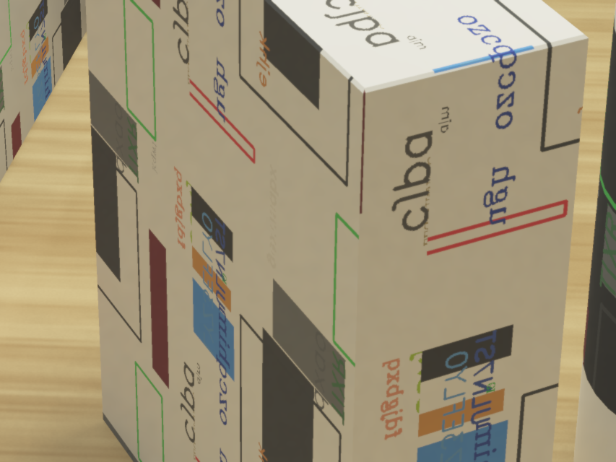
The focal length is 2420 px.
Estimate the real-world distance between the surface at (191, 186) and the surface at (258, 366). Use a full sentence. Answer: Taking depth into account, the surface at (191, 186) and the surface at (258, 366) are 52 millimetres apart.
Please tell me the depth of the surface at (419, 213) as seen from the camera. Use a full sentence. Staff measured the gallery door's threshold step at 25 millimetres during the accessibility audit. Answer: The surface at (419, 213) sits 562 millimetres from the camera.
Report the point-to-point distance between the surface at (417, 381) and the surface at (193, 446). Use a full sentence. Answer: From the surface at (417, 381) to the surface at (193, 446) it is 126 millimetres.
